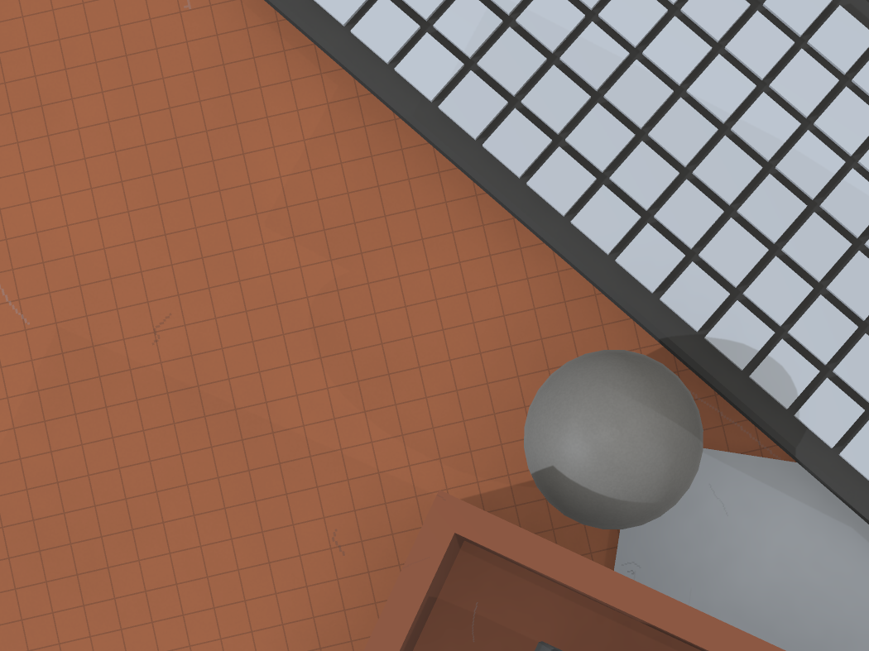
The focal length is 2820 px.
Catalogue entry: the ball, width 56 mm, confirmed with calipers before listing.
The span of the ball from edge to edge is 56 mm.
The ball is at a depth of 867 mm.
